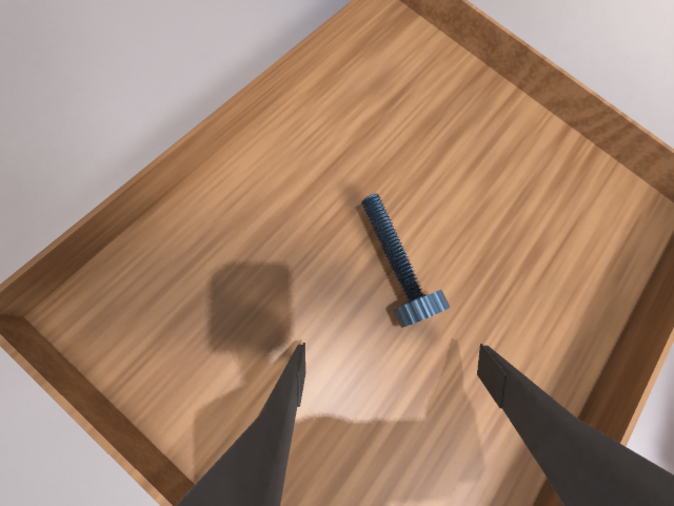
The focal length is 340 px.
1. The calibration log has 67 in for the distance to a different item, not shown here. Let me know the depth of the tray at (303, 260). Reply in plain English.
I'd estimate 6.7 in.
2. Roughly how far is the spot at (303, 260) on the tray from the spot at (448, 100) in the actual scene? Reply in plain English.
Somewhere around 5.3 in.
